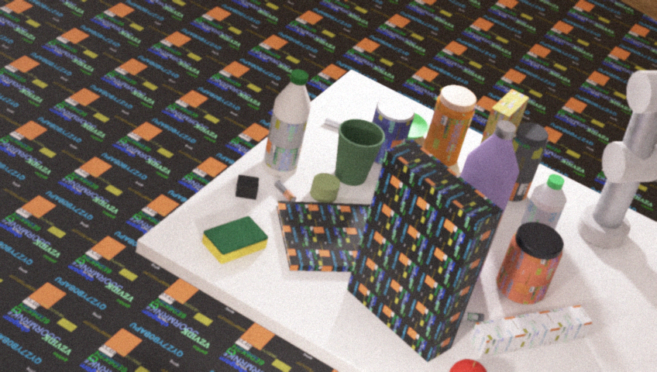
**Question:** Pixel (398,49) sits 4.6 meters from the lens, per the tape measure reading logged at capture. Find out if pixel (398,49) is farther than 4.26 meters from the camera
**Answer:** Yes.

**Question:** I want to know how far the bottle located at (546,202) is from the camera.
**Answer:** 2.43 meters.

